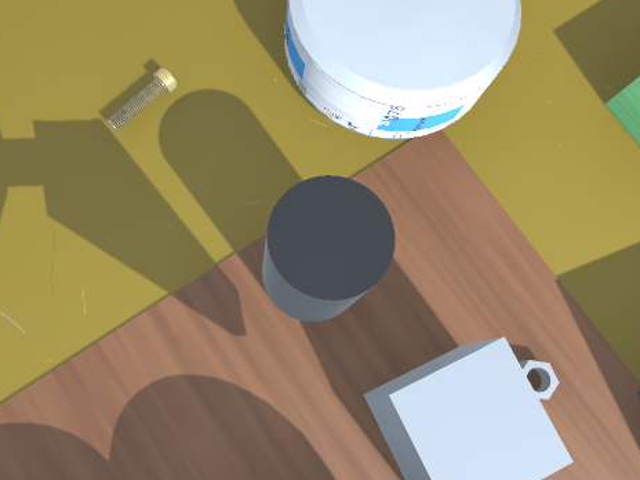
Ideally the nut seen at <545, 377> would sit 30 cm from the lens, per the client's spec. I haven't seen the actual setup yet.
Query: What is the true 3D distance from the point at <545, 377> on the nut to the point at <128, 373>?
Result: 14.9 cm
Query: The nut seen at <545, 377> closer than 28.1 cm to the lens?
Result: Yes
